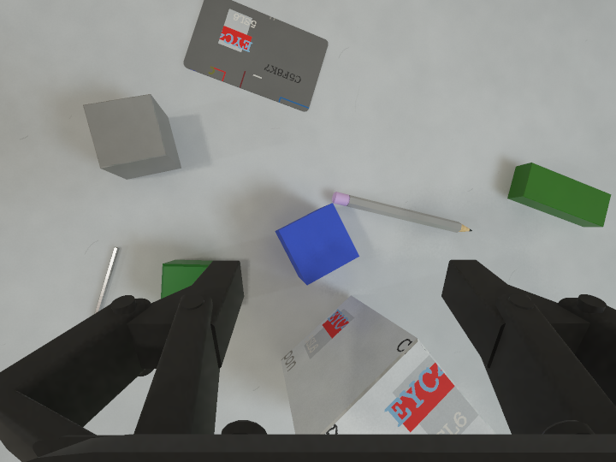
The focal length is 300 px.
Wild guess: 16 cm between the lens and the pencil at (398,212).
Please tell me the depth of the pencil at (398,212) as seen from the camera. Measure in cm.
The distance from the camera to the pencil at (398,212) is 21.1 centimeters.
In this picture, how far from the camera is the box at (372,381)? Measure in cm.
Seen from the camera, the box at (372,381) lies at a depth of 12.2 centimeters.
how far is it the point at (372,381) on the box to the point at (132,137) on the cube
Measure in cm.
Between the point at (372,381) on the box and the point at (132,137) on the cube, the distance is 16.6 centimeters.
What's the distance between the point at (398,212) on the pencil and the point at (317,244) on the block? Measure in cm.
A string stretched from the point at (398,212) on the pencil to the point at (317,244) on the block would measure 7.2 centimeters.
